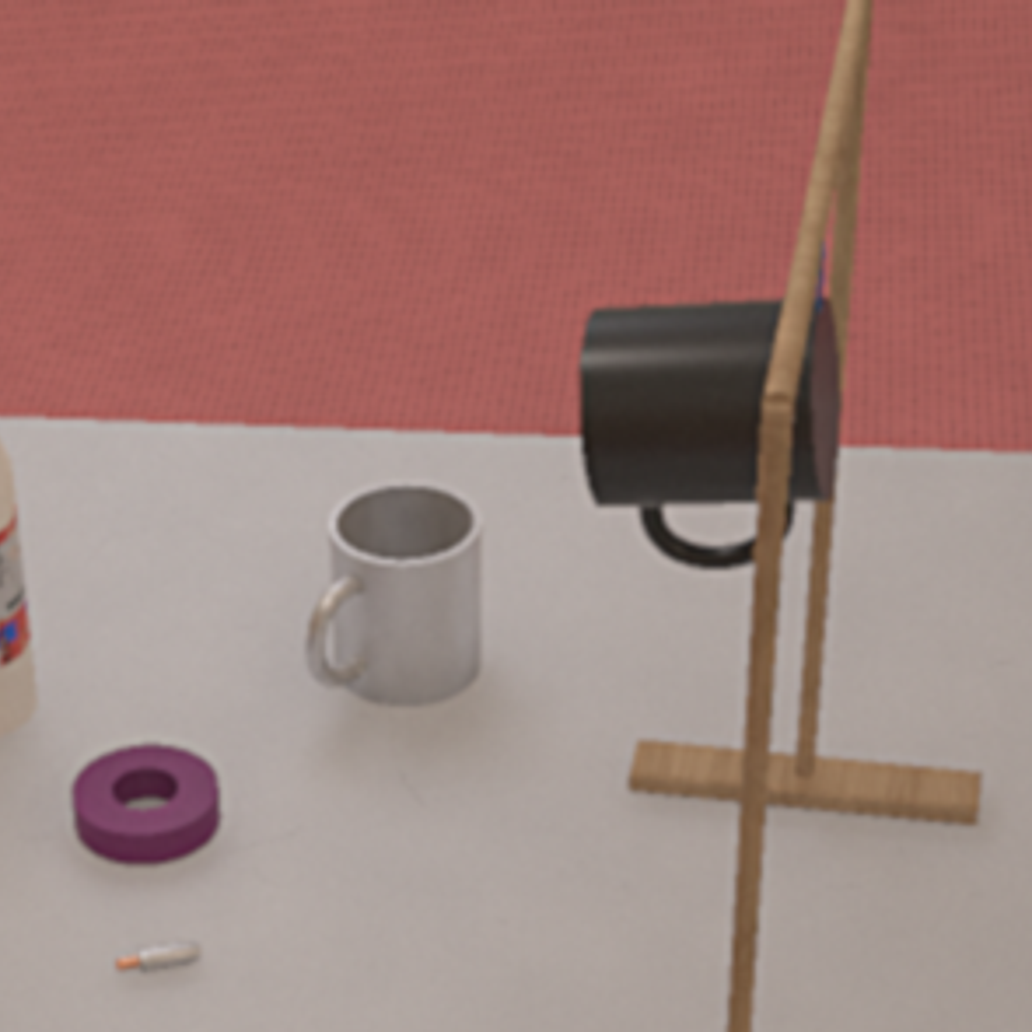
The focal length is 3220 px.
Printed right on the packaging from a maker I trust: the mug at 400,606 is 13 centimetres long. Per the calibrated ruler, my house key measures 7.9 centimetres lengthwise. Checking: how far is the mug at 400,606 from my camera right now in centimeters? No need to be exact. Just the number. 183
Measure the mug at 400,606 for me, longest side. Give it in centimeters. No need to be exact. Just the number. 13
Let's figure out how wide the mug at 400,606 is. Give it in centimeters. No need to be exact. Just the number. 9
